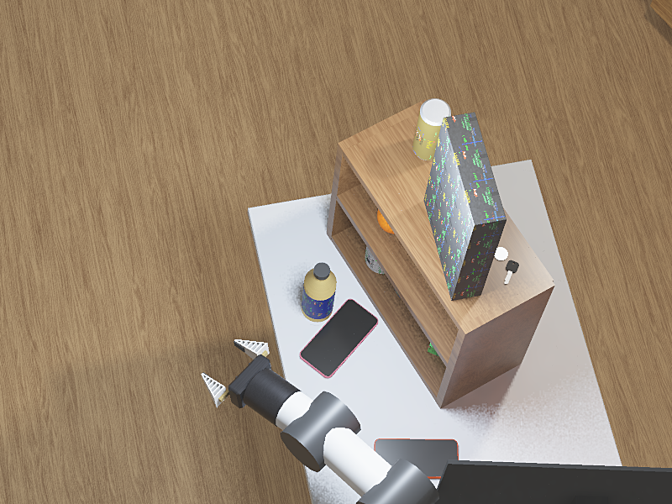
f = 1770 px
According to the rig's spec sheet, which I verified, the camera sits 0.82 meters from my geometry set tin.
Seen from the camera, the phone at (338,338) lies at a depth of 3.33 meters.
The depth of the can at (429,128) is 2.98 meters.
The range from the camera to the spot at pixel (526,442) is 3.27 meters.
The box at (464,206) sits 2.75 meters from the camera.
